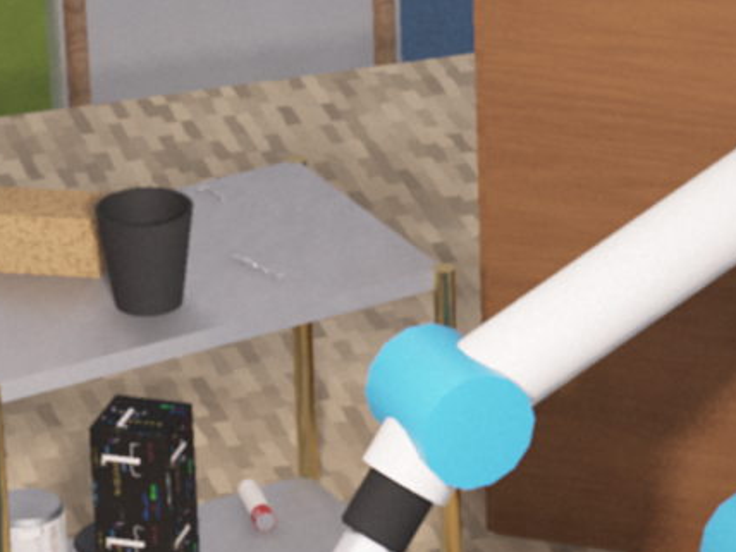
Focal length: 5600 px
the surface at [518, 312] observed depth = 14.3 feet
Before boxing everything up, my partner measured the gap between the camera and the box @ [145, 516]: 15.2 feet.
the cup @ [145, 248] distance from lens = 14.8 feet
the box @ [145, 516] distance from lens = 15.2 feet
